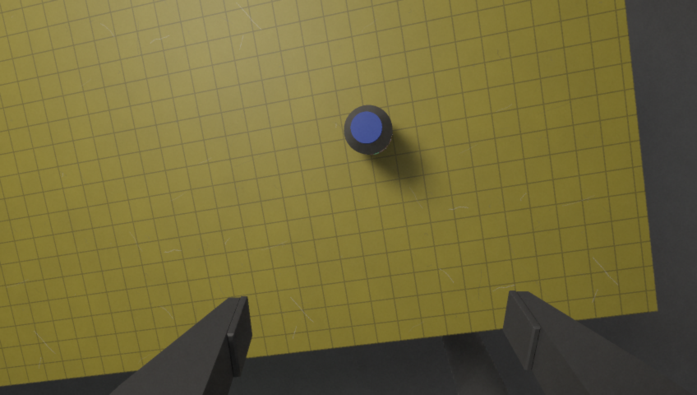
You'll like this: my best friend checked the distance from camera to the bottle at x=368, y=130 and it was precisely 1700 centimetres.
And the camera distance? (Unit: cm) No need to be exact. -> I think there's been a mix-up: it looks like 38 centimetres, not 1700 centimetres.
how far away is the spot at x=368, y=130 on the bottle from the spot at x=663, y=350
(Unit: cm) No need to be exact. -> 138 centimetres.
